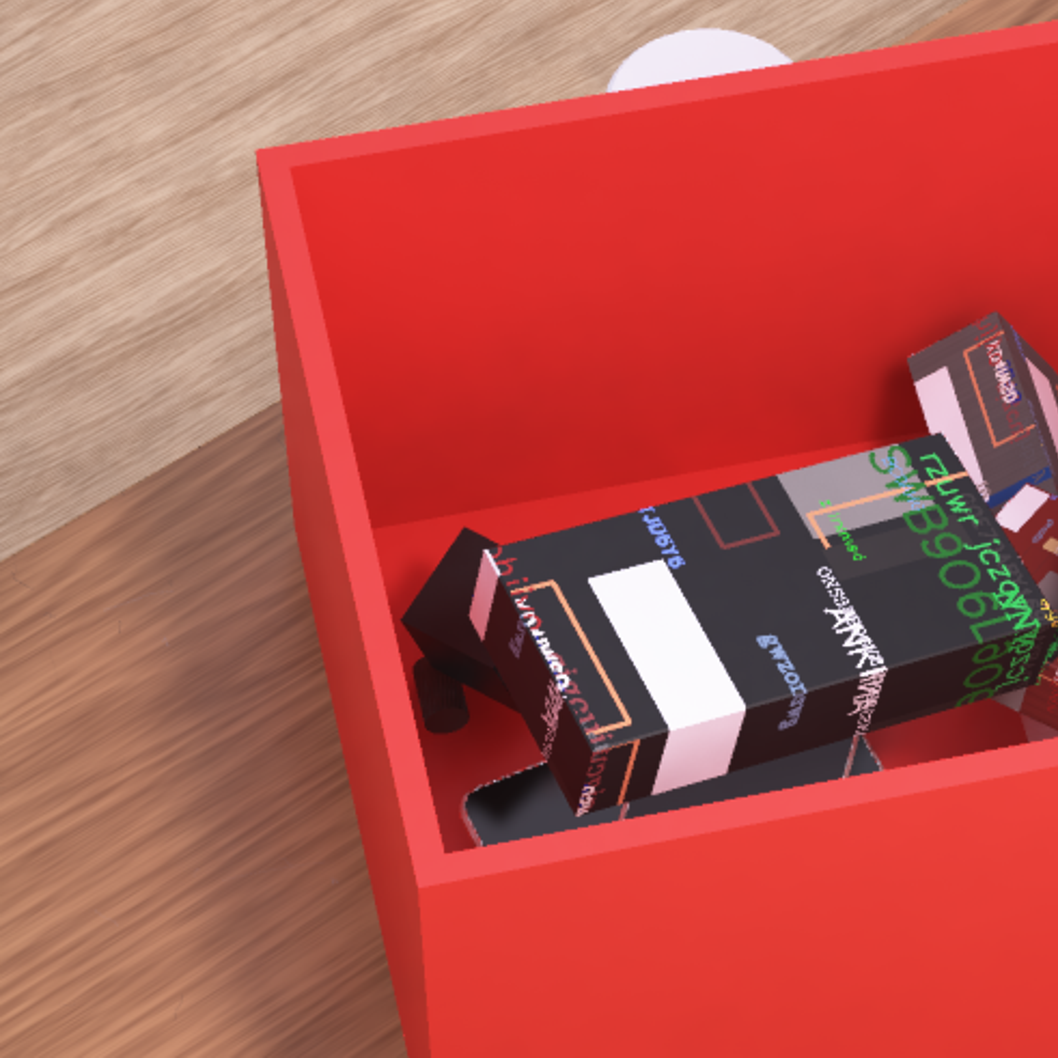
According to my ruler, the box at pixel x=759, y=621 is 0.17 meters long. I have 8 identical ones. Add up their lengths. 1.36 meters
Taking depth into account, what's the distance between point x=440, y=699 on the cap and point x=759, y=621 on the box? 0.22 meters
